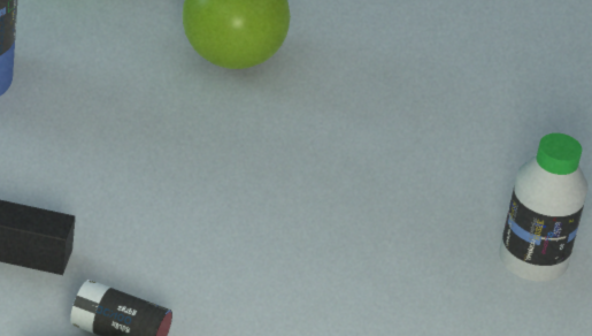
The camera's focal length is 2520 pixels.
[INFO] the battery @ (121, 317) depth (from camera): 1.68 metres
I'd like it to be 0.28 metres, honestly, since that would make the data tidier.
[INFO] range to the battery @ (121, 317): 1.68 metres
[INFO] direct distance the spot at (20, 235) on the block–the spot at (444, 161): 0.35 metres
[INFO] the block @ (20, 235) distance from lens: 1.73 metres
